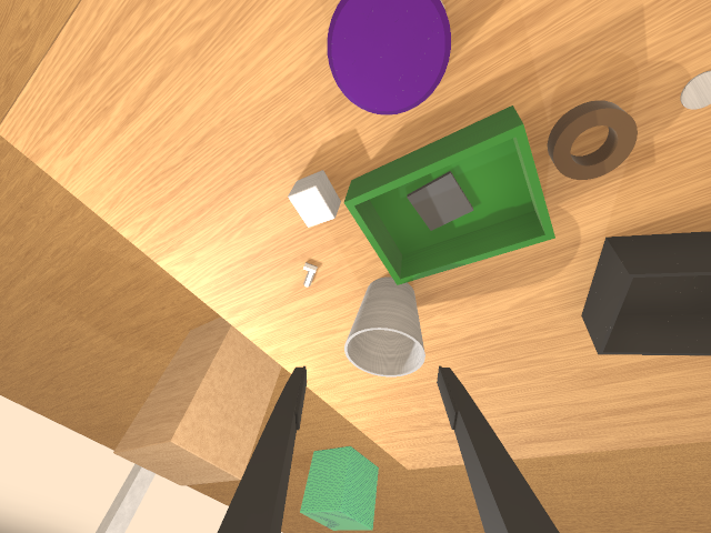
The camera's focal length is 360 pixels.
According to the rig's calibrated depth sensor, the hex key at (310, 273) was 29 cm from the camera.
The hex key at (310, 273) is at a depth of 29 cm.
